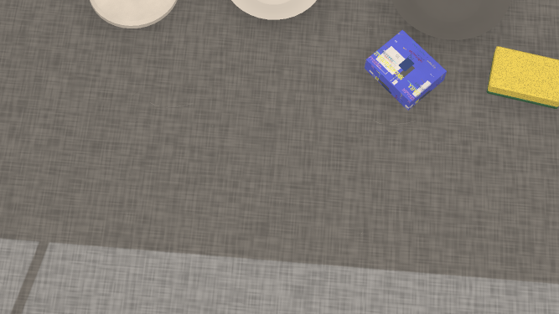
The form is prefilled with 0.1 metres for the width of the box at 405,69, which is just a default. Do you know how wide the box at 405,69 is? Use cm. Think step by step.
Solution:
Depth ≈ 158.3 cm
Opposite edges: (382, 46), (428, 92)
Size in pixels = √((428 - 382)² + (92 - 46)²) = 65 px
Focal length ≈ 1180 px
True size = depth · size in pixels / focal length = 158.3 · 65 / 1180 = 8.7 cm
